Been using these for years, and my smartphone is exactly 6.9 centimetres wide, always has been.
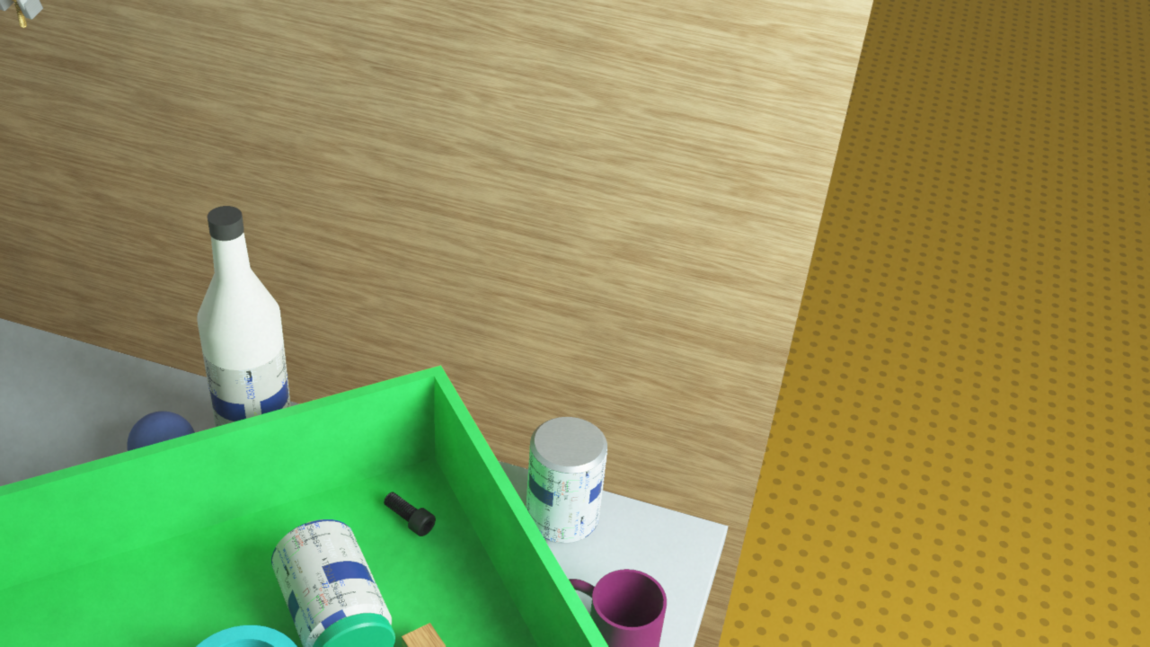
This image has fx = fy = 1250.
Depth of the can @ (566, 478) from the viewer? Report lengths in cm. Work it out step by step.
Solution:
Actual span ≈ 7.0 cm
Opposite edges: (528, 476), (602, 483)
Apparent span = √((602 - 528)² + (483 - 476)²) = 74 px
Depth = focal length × actual span / apparent span = 1250 × 7.0 / 74 = 118.2 cm
